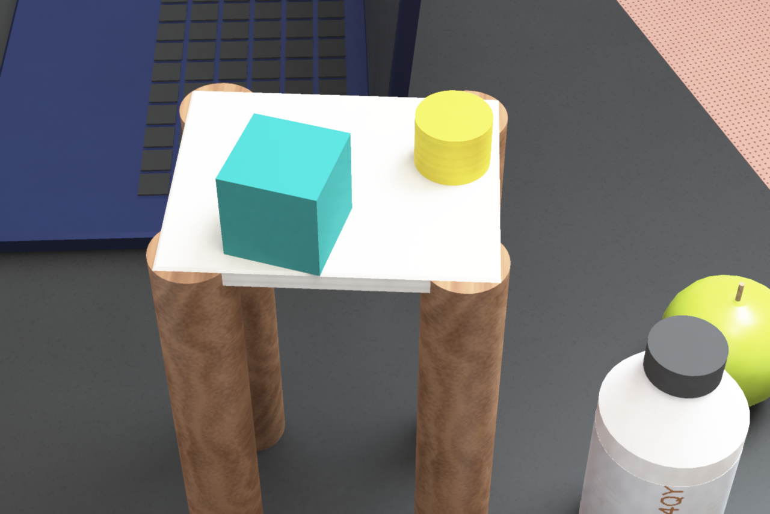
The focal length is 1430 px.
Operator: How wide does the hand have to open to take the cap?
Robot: 26 millimeters.
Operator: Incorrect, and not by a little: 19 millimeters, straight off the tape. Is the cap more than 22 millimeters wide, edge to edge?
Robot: No.
